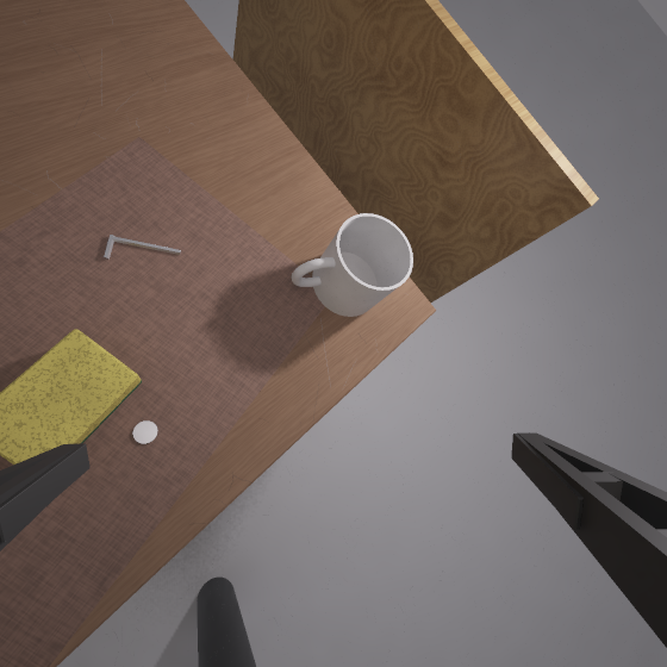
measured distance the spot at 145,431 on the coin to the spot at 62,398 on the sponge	2.7 inches
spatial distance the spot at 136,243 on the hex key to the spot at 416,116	15.2 inches
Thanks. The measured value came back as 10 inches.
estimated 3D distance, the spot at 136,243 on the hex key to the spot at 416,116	10 inches
